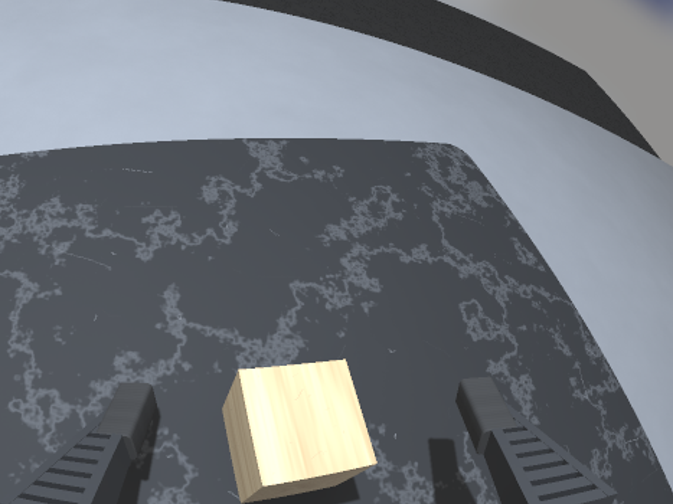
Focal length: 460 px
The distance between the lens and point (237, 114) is 0.261 metres.
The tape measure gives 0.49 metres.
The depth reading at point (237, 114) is 0.49 metres.
